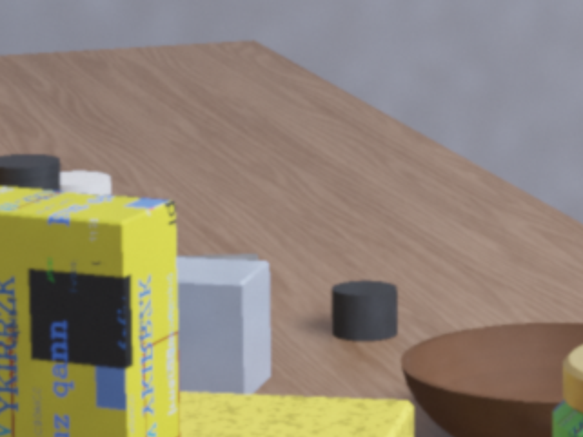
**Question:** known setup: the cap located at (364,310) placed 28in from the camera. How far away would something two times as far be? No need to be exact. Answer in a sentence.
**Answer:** Going by the figure you gave, it's 56in.

